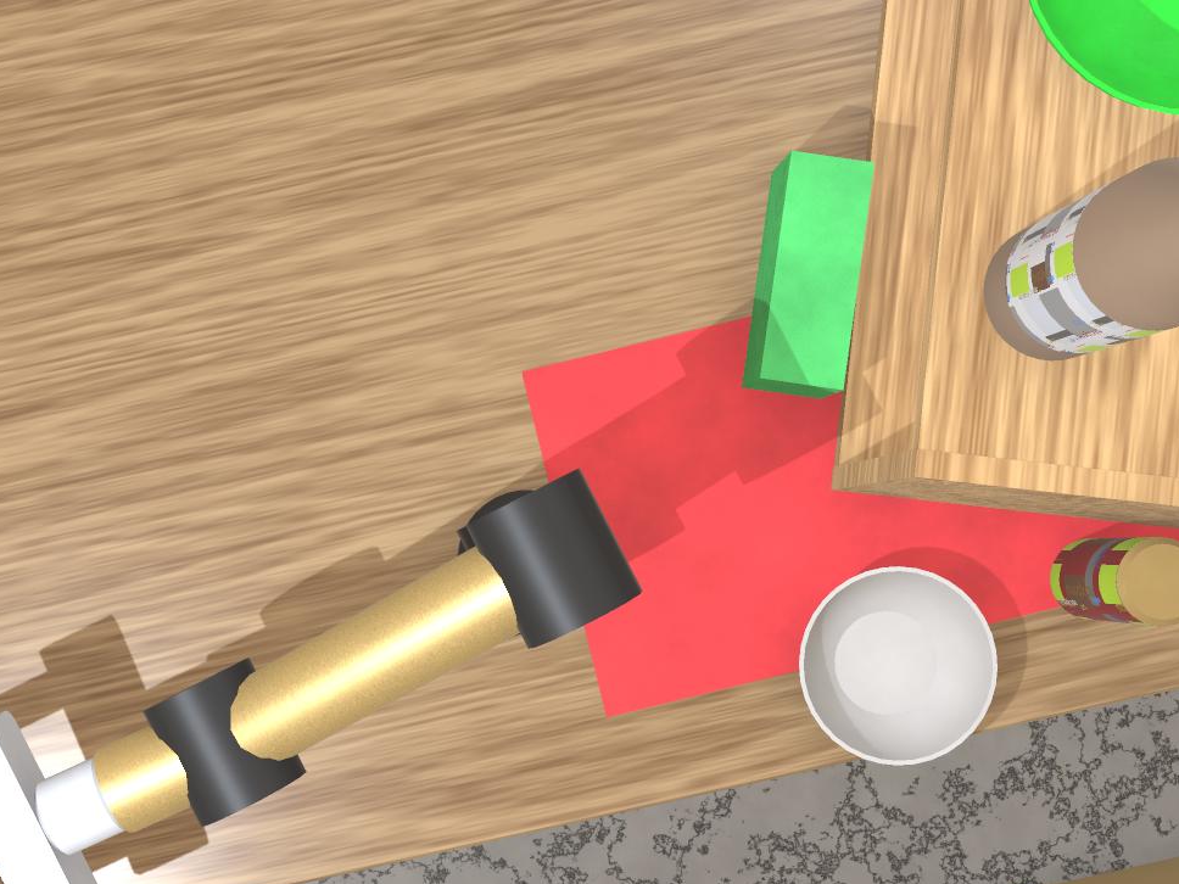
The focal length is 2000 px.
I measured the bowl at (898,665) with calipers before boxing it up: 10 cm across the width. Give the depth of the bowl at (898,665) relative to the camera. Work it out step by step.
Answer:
Real span ~ 10.0 cm (as stated)
Edge pixels: (810, 622), (985, 709)
Apparent span = sqrt((985 - 810)**2 + (709 - 622)**2) = 195 px
Distance = focal length * real span / apparent span = 2000 * 10.0 / 195 = 102.6 cm
